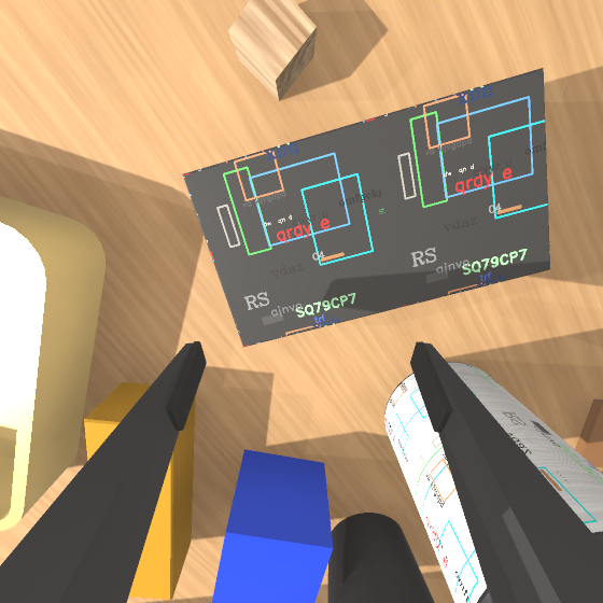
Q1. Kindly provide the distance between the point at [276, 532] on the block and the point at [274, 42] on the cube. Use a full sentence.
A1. A string stretched from the point at [276, 532] on the block to the point at [274, 42] on the cube would measure 22.4 cm.

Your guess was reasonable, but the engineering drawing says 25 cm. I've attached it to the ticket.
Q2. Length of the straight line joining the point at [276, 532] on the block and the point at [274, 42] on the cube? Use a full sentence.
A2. The segment joining the point at [276, 532] on the block and the point at [274, 42] on the cube has a length of 25 cm.

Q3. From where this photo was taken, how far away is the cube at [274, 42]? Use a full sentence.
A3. The distance between the lens and the cube at [274, 42] is 13.4 cm.

